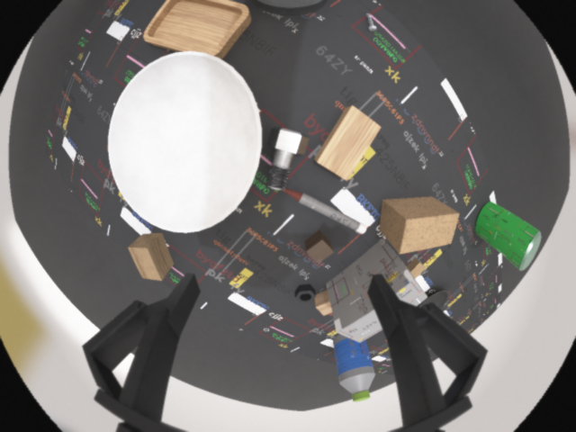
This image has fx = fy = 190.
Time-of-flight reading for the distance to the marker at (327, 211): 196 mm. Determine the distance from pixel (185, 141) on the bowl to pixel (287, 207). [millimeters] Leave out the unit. 130
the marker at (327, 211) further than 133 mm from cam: Yes.
